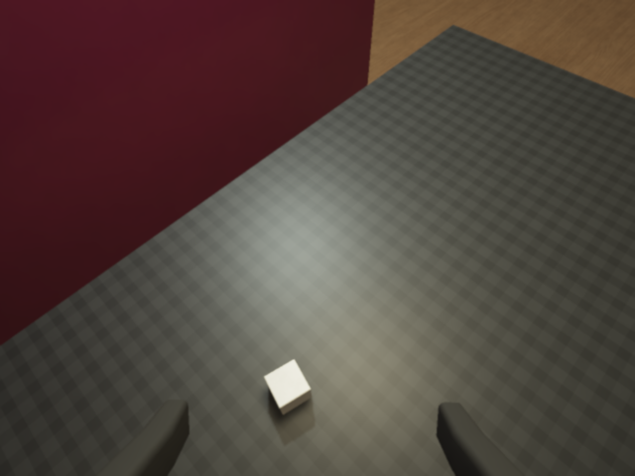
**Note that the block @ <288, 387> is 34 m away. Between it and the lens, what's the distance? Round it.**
I think there's been a mix-up: it looks like 34 centimeters, not 34 m.

